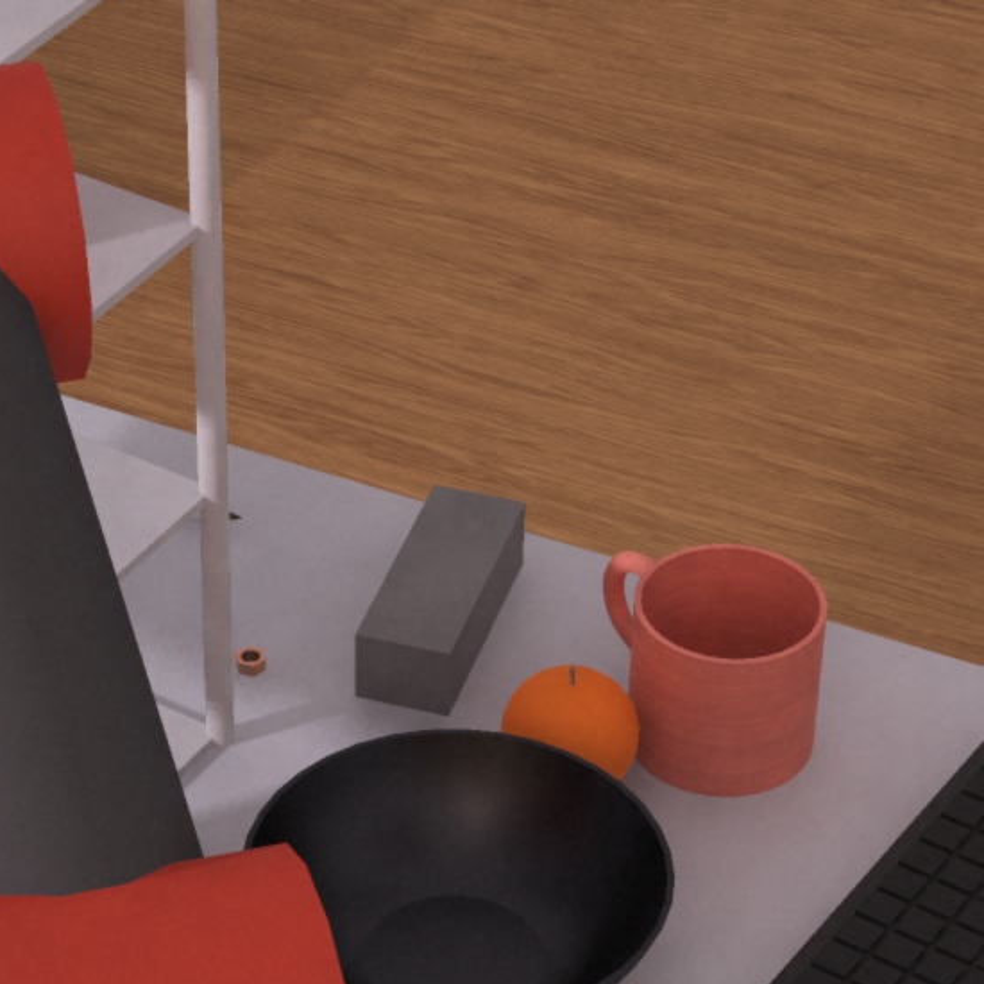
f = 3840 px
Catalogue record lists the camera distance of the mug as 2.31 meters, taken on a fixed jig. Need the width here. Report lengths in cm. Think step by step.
Depth ~ 231.0 cm (from the question)
Endpoints: (630, 678), (819, 662)
Apparent span = sqrt((819 - 630)**2 + (678 - 662)**2) = 190 px
Actual span = depth * apparent span / focal length = 231.0 * 190 / 3840 = 11.4 cm
